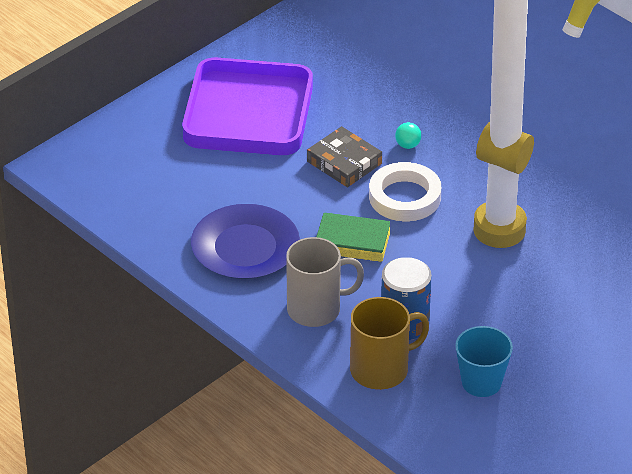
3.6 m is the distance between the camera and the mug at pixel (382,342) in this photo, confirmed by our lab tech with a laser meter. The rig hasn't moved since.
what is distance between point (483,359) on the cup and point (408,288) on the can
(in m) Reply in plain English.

Straight line: 0.15 m.

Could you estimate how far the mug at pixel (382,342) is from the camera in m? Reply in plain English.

That's 3.6 m.

